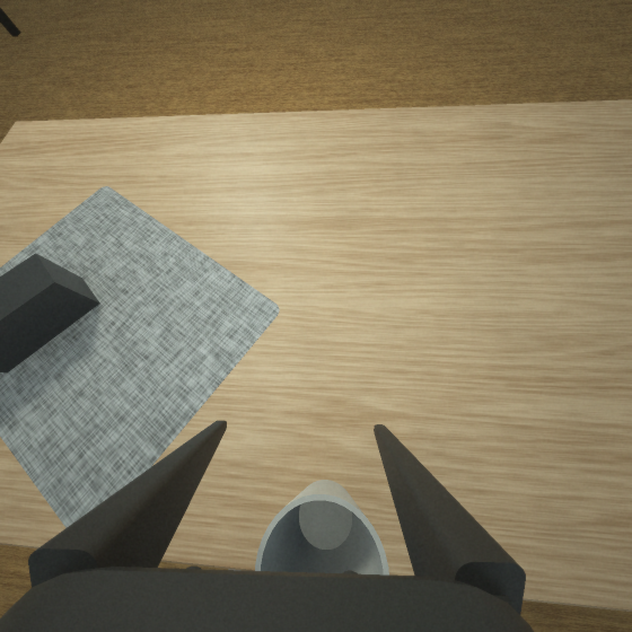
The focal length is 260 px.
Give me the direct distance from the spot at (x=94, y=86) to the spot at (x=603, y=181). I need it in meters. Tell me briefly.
Estimated: 2.695 m.
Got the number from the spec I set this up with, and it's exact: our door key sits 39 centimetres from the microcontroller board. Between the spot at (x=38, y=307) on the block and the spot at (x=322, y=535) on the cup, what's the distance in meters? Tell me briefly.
About 0.336 m.
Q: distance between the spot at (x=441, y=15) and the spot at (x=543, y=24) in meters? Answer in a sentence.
It's about 0.637 m.
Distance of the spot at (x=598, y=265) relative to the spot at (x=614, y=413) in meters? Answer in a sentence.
That's roughly 0.153 m.
